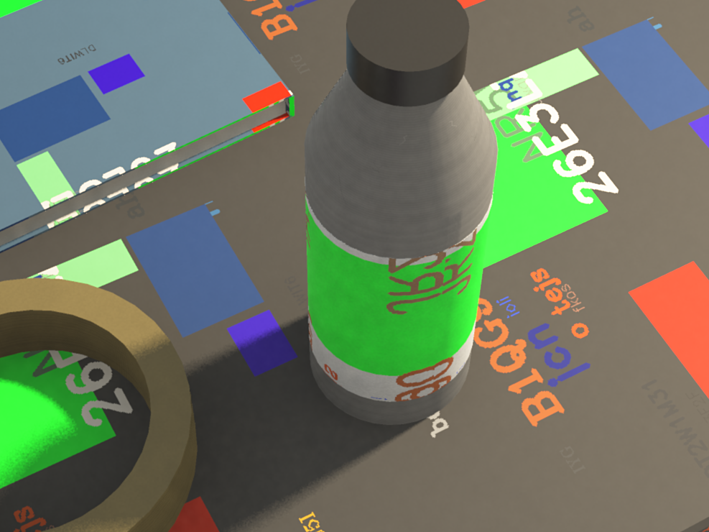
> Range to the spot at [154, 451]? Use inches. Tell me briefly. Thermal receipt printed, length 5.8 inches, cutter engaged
That's 18.4 inches.
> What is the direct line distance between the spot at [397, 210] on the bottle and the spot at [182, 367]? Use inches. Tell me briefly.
Just about 4.2 inches.
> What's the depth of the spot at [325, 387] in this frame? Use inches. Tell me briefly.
Close to 19.7 inches.
